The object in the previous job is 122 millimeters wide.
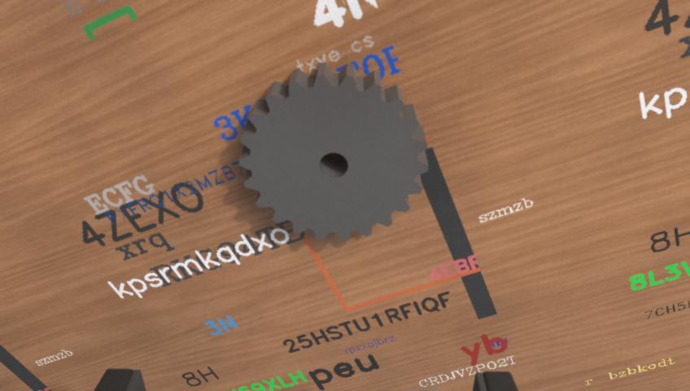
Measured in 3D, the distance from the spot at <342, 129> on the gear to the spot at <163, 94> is 53 millimeters.
